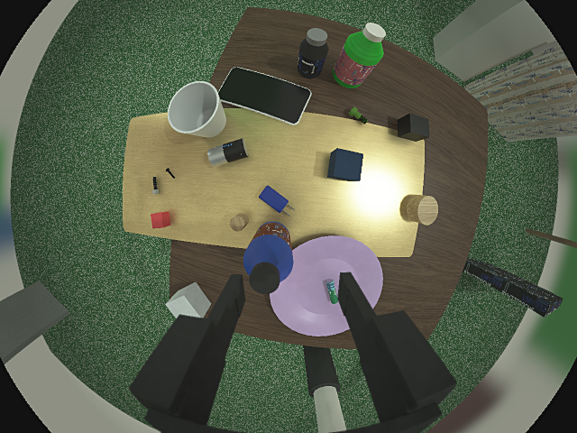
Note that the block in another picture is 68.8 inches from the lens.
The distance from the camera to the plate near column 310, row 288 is 14.2 inches.
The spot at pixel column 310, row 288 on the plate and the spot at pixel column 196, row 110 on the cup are 15.3 inches apart.
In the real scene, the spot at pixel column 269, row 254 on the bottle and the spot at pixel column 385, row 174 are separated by 10.5 inches, point to point.
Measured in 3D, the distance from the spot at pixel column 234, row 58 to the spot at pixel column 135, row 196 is 13.6 inches.
